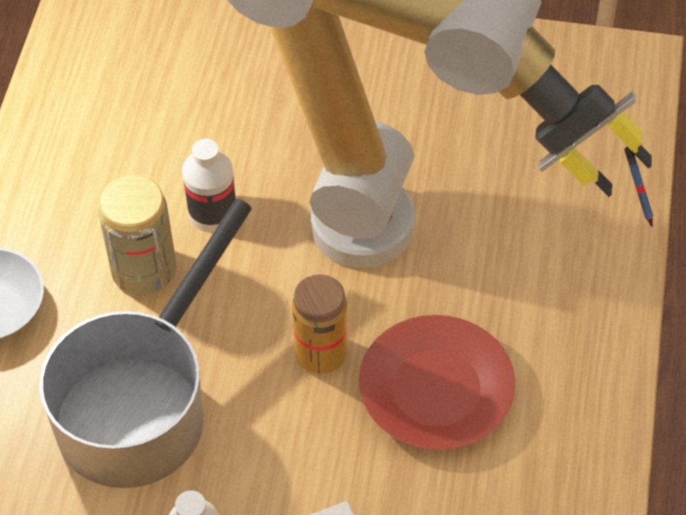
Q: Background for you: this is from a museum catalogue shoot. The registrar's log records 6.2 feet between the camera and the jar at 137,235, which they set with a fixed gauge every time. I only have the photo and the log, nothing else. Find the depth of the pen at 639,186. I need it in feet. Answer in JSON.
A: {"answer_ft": 5.9}
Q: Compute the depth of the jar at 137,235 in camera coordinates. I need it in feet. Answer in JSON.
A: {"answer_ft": 6.2}
